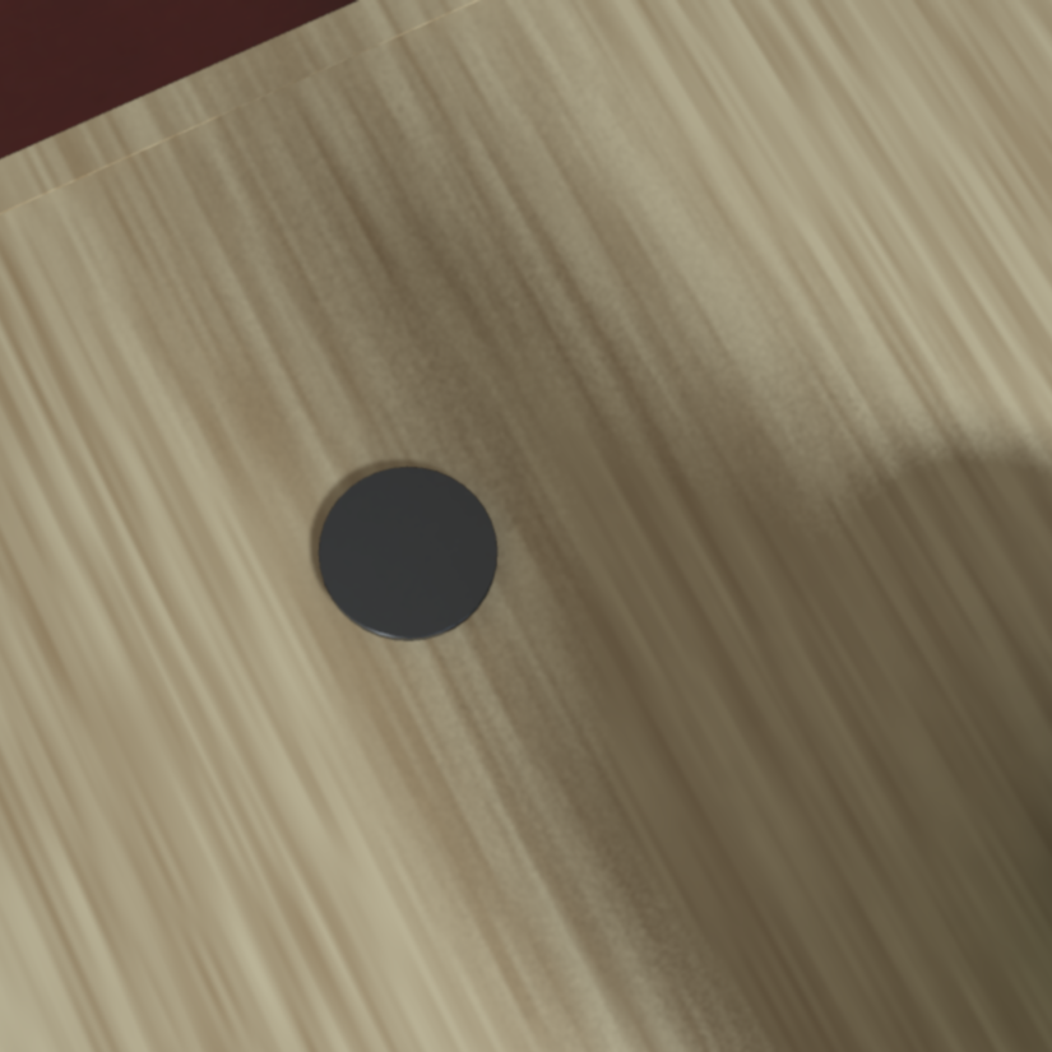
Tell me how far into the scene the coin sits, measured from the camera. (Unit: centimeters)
24.5
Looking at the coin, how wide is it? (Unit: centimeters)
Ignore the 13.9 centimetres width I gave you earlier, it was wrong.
2.5
